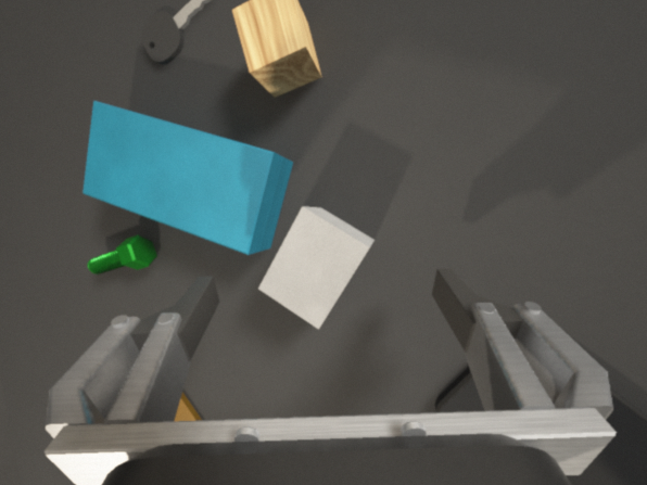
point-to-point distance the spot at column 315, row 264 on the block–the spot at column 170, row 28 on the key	16.4 cm
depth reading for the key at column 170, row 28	16.5 cm
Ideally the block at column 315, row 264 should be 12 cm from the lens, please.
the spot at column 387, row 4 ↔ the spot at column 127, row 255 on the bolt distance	20 cm
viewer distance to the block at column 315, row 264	12.6 cm
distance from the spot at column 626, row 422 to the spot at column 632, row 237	8.6 cm
